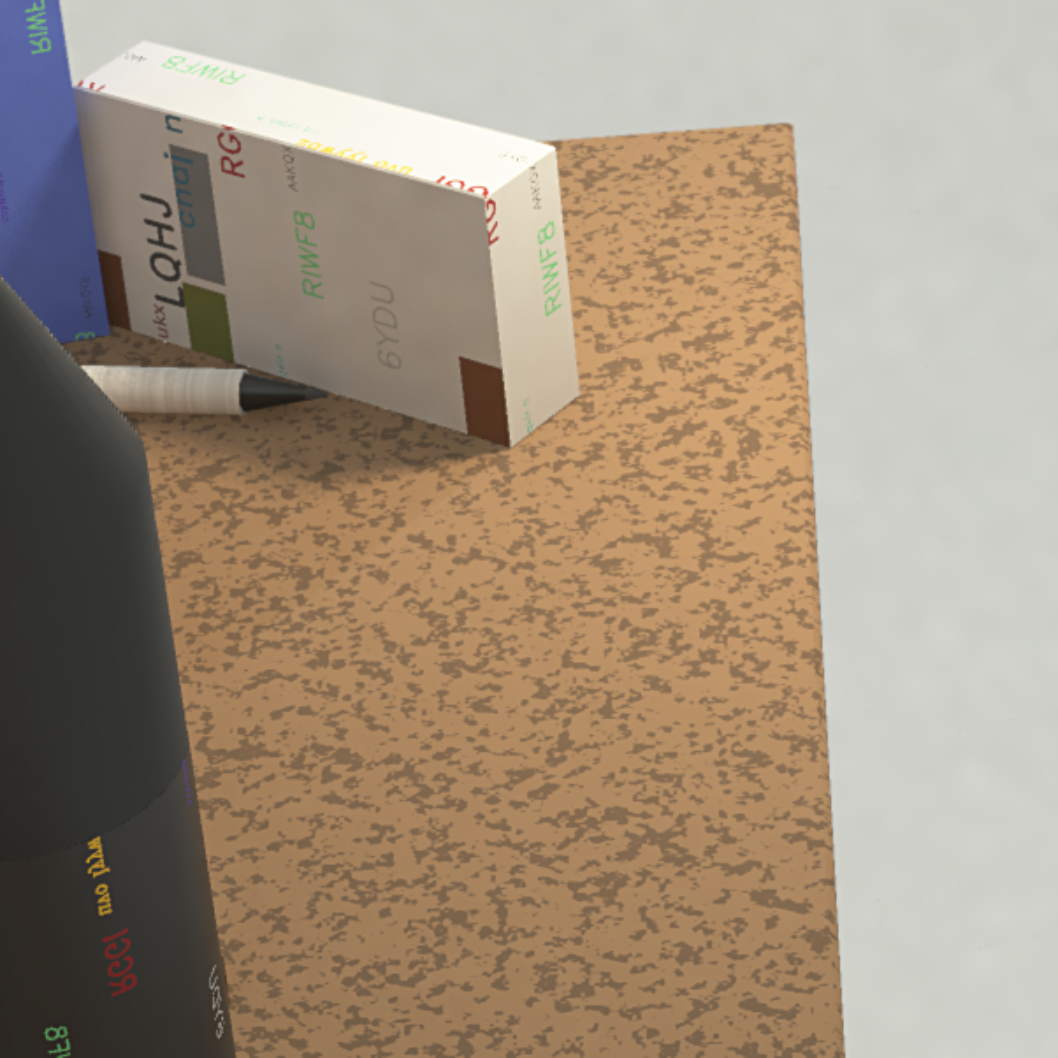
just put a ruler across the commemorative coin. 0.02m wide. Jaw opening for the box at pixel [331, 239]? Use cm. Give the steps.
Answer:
Depth ≈ 163.0 cm
Edge pixels: (290, 379), (363, 96)
Apparent size = √((363 - 290)² + (379 - 96)²) = 292 px
Focal length ≈ 5040 px
Real size = depth × apparent size / focal length = 163.0 × 292 / 5040 = 9.4 cm
